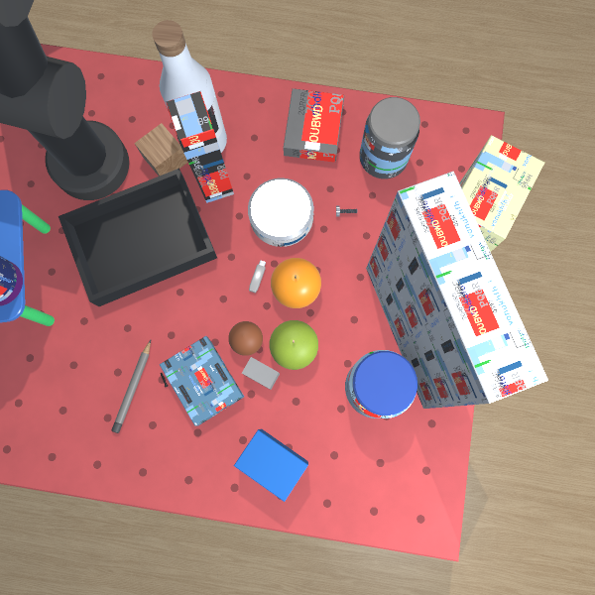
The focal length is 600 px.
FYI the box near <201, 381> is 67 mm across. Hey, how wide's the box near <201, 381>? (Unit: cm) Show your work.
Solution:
Physical span ≈ 6.7 cm (your figure)
There's nothing to calculate: the width is 6.7 cm.
